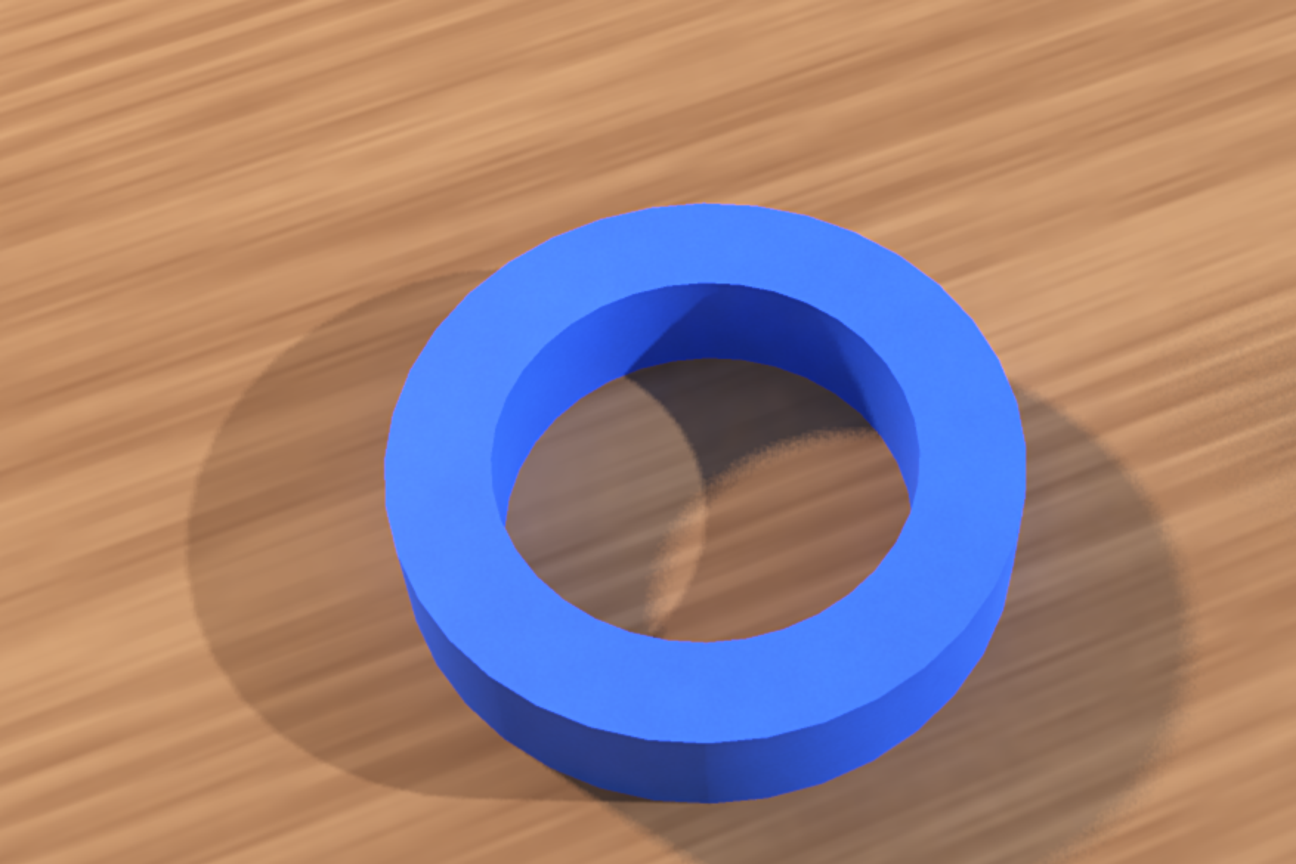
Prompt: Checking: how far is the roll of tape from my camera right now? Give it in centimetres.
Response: about 43.4 cm

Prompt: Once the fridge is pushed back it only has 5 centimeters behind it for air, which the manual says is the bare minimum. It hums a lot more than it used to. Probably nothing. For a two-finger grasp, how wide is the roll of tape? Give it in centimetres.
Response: about 11.1 cm

